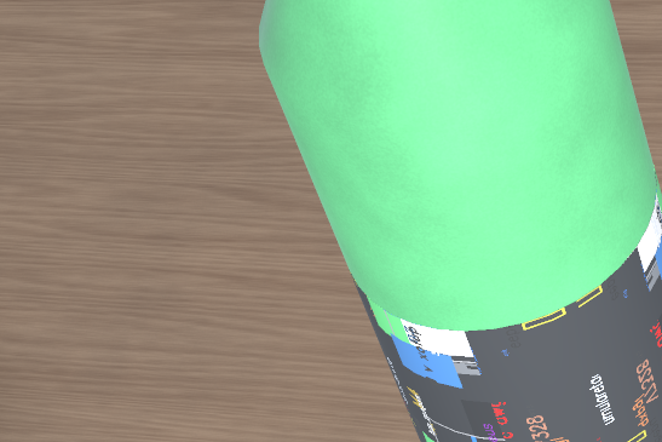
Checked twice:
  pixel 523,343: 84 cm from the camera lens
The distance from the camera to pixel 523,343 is 84 cm.
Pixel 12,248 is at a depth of 127.1 cm.
